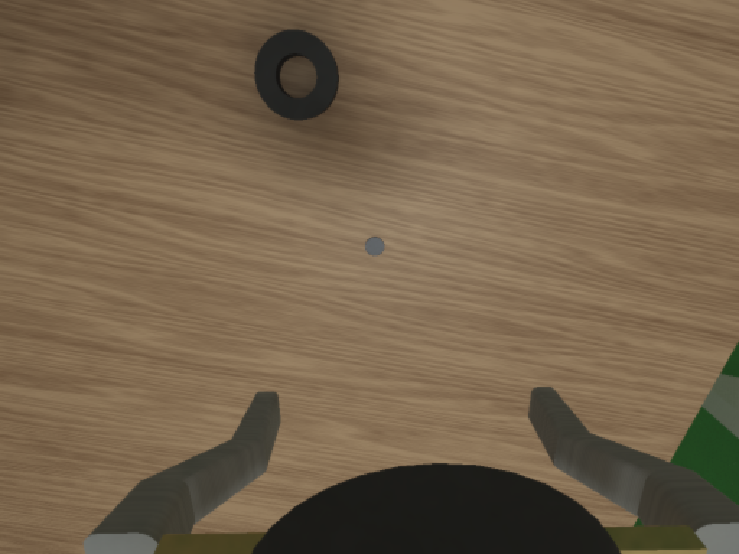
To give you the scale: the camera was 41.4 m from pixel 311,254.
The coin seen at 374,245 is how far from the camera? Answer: Close to 40.9 cm.
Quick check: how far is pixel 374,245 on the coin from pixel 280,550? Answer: Roughly 35.1 cm.
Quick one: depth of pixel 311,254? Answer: That 41.4 m doesn't fit this picture. I'd estimate 41.4 cm.
